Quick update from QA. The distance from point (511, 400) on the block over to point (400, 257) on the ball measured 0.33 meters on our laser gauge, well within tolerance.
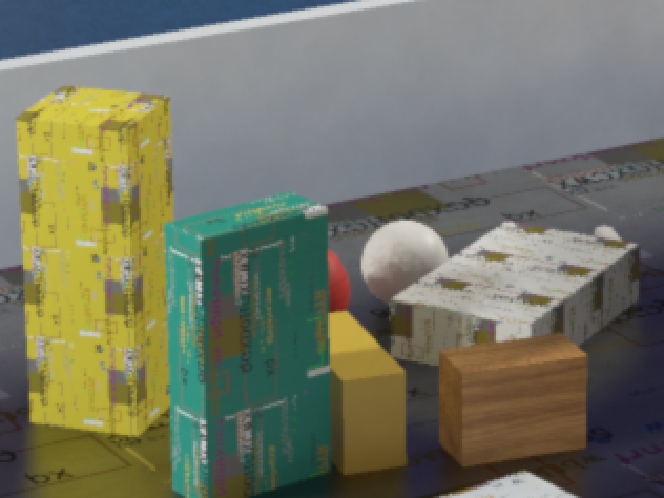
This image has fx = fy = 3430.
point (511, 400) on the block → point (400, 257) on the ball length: 0.33 meters.
